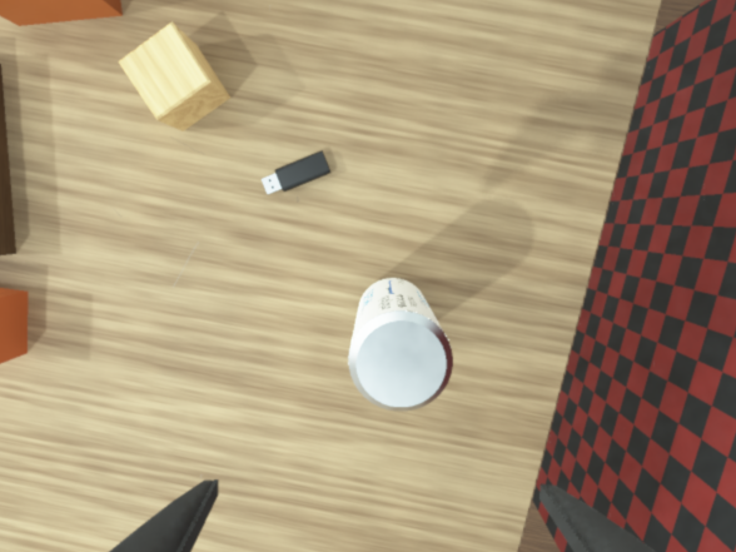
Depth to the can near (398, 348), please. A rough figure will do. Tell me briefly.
That's 23 cm.
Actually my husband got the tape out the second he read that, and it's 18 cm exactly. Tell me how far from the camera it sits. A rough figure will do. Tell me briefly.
You said it's 18 cm.
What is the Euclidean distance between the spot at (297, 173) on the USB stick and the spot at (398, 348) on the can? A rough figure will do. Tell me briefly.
I get 13 cm.
